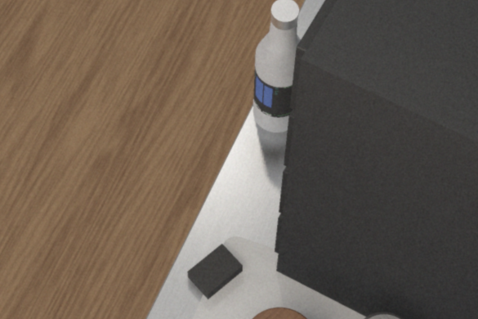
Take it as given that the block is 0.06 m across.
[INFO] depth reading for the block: 1.41 m
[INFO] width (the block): 0.06 m
